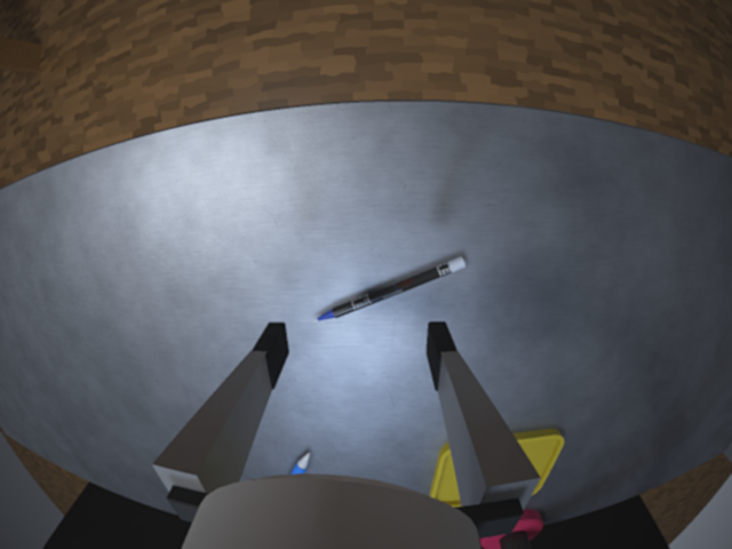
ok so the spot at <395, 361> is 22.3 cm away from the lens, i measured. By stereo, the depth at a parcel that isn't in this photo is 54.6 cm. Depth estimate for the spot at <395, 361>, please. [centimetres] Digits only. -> 22.3
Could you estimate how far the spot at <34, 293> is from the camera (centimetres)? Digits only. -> 22.5
